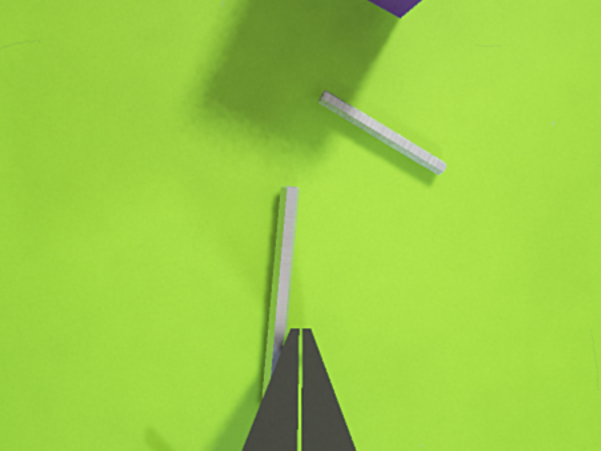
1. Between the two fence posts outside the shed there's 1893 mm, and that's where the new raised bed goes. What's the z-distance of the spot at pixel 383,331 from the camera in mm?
190 mm
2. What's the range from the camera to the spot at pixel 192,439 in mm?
175 mm
